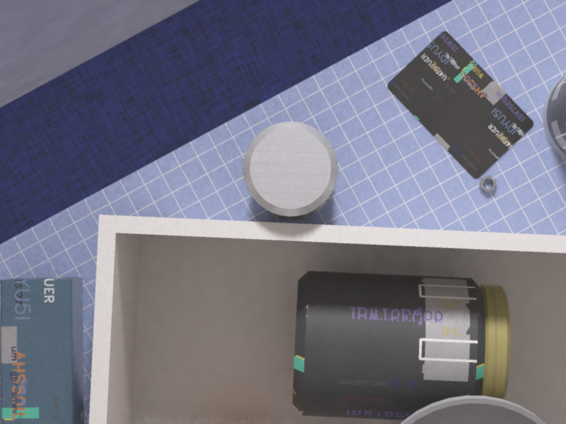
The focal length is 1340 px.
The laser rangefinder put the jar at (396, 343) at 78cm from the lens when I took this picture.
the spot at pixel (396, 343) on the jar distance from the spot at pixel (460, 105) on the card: 18cm.
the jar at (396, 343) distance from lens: 78cm.
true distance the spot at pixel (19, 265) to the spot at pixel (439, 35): 31cm.
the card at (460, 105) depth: 87cm.
